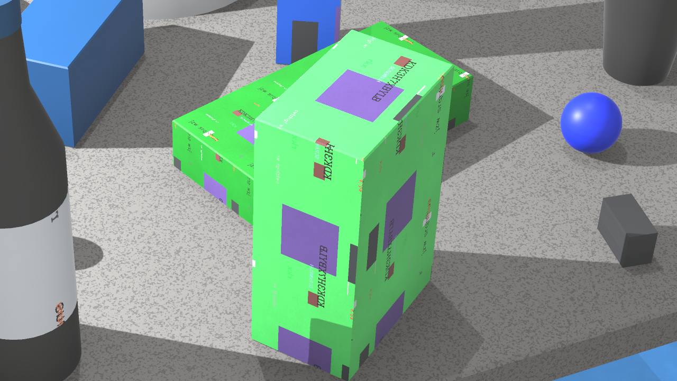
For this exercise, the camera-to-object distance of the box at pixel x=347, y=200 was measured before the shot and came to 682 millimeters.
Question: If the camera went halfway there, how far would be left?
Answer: Going by the figure you gave, it's 341 millimeters.

